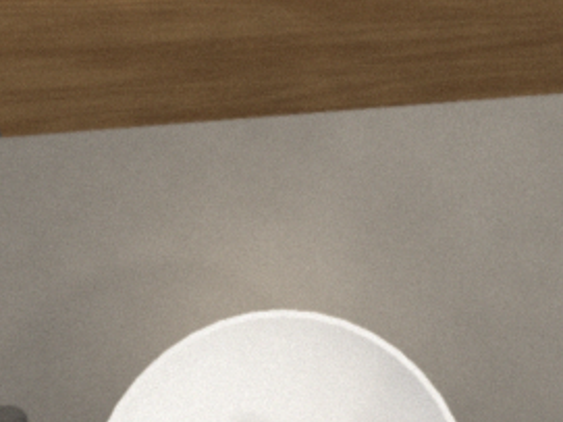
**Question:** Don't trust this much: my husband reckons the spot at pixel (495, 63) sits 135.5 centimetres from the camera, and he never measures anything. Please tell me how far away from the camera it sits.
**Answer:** ~103.8 centimetres

